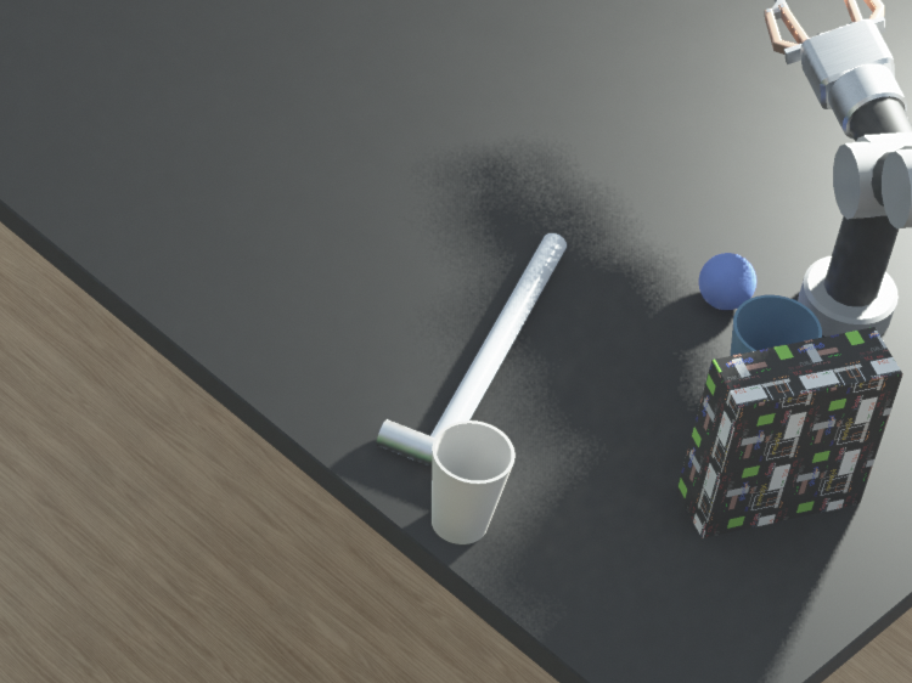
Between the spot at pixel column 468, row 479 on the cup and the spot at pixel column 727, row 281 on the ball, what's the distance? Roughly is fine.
0.4 m
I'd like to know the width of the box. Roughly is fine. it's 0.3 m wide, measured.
0.3 m
